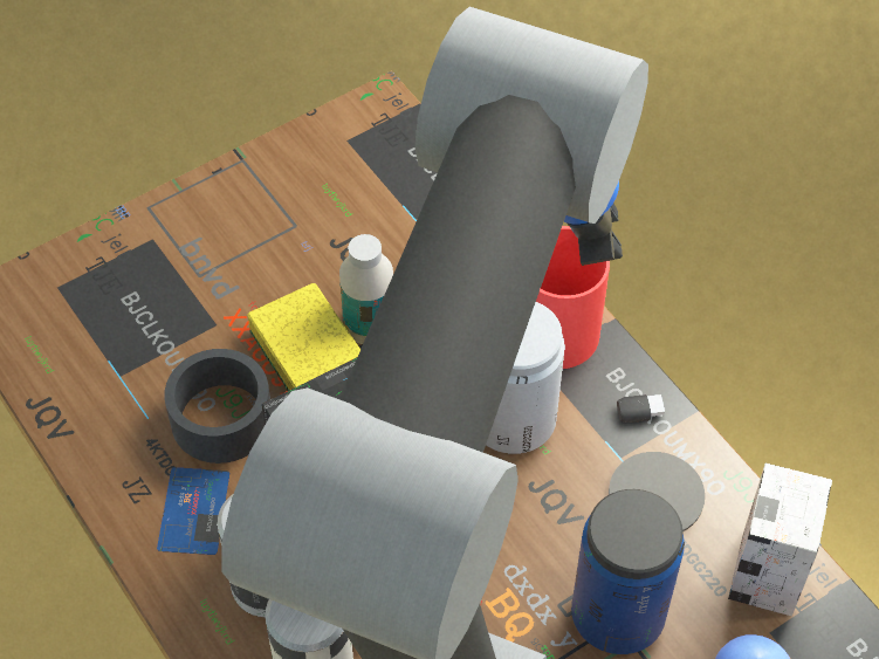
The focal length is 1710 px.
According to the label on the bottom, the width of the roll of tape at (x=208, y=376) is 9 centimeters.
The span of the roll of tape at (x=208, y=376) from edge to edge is 9 centimeters.
